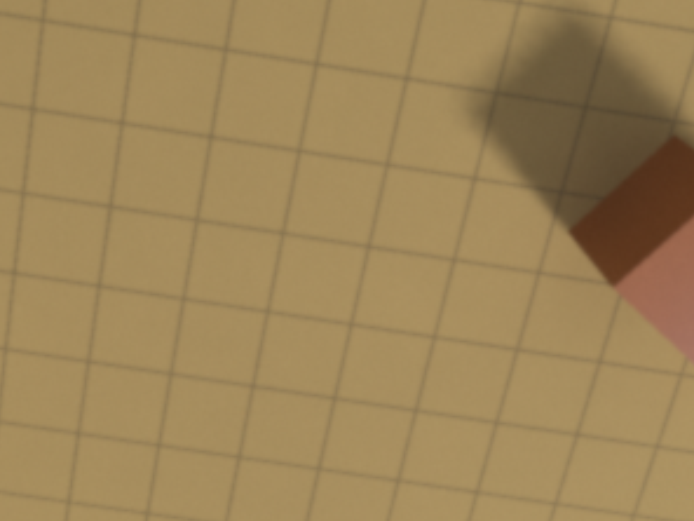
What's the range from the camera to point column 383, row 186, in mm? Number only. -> 145
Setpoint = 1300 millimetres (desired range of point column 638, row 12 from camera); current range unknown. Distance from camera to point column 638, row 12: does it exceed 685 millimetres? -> Nope.
